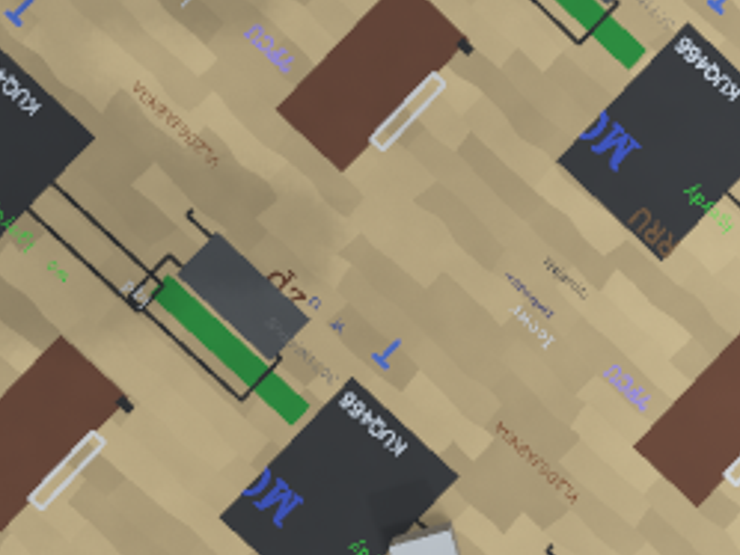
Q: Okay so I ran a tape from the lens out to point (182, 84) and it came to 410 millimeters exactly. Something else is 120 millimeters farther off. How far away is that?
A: 530 millimeters
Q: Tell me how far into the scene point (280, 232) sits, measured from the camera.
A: 402 millimeters
